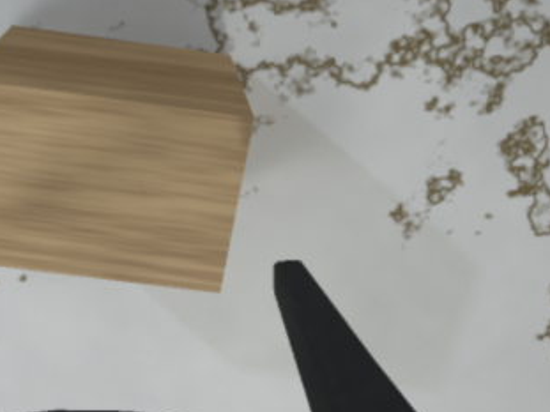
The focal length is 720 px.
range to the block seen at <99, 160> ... 17.9 cm
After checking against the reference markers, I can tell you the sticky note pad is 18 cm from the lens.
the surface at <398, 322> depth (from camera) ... 29.4 cm
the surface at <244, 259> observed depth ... 27.2 cm
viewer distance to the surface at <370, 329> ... 29.4 cm
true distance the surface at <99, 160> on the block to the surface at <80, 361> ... 13 cm
